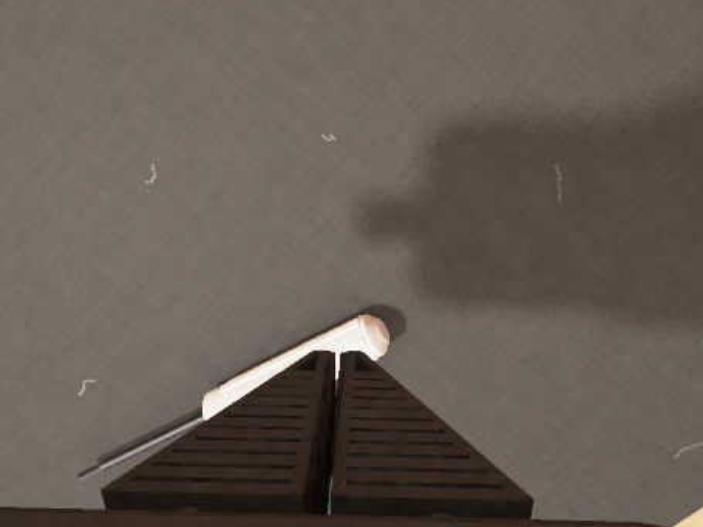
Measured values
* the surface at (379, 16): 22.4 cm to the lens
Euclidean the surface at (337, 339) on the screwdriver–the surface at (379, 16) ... 11.7 cm
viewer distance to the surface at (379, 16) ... 22.4 cm
